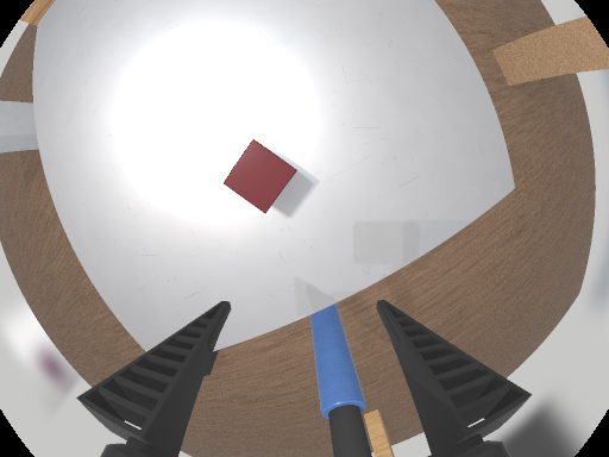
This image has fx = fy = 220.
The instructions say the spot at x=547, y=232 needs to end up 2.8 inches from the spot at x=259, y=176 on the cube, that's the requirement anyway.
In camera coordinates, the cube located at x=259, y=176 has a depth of 6.9 inches.
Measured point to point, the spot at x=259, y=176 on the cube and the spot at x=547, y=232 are 109 inches apart.
